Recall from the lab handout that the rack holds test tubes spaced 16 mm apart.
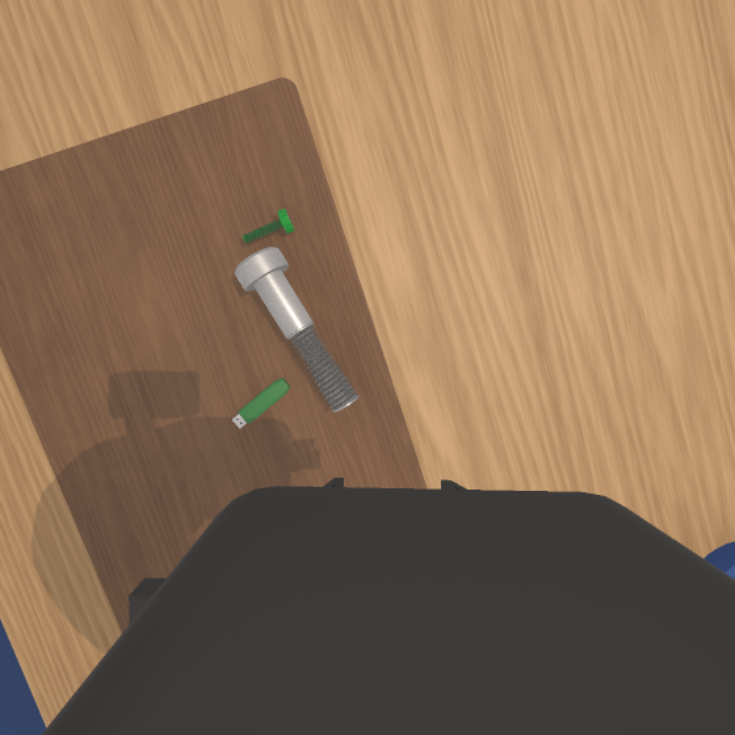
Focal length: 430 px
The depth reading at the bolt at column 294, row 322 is 255 mm.
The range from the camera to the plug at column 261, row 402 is 278 mm.
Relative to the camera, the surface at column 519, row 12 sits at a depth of 266 mm.
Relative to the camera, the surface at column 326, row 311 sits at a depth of 280 mm.
